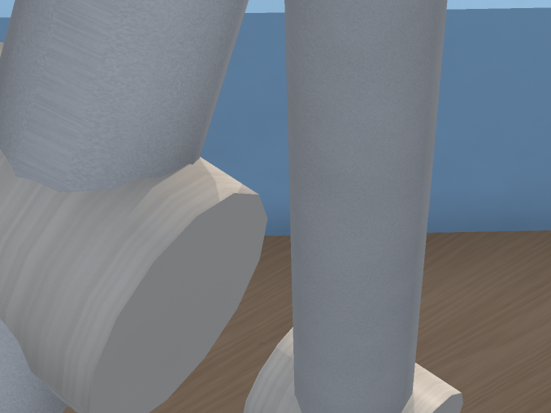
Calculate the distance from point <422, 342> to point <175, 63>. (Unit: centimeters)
54.2cm
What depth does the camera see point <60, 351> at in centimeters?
38.8cm
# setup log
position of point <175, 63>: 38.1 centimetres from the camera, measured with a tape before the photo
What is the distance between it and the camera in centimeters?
38.1cm
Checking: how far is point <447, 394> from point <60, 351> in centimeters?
36.8cm
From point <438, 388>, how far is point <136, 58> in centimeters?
38.5cm
